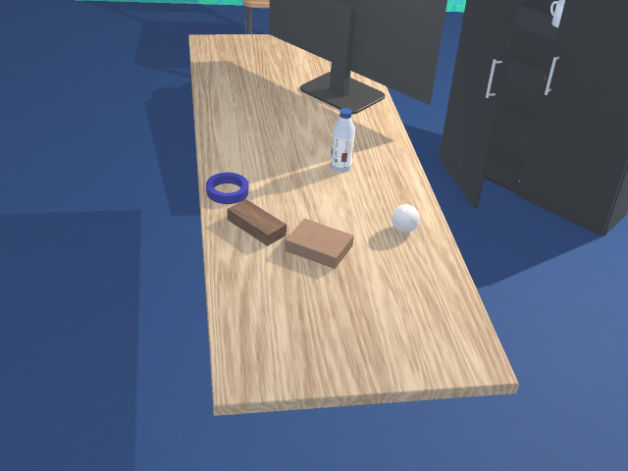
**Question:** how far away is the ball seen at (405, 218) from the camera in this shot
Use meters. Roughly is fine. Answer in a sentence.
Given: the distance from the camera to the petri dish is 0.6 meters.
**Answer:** The z-distance from the camera to the ball seen at (405, 218) is 2 meters.

